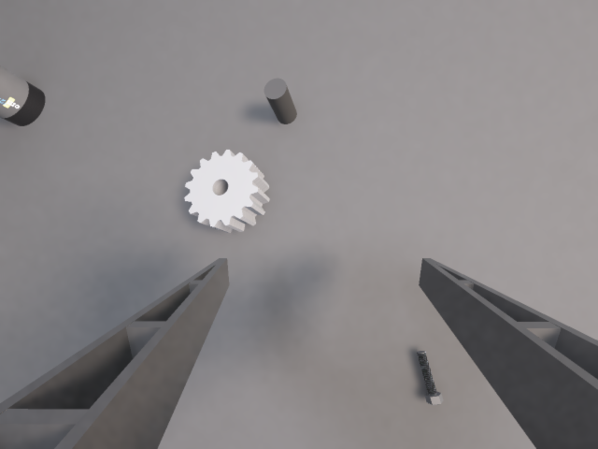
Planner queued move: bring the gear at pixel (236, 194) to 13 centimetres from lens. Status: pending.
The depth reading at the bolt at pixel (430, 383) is 15.1 centimetres.
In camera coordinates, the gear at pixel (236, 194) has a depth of 18.4 centimetres.
